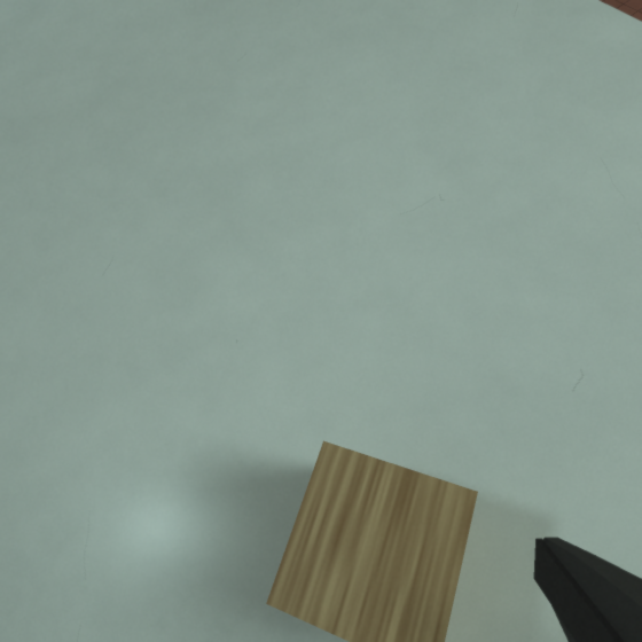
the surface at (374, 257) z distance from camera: 31.3 cm
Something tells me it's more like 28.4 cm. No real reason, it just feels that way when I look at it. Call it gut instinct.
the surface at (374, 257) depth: 31.3 cm
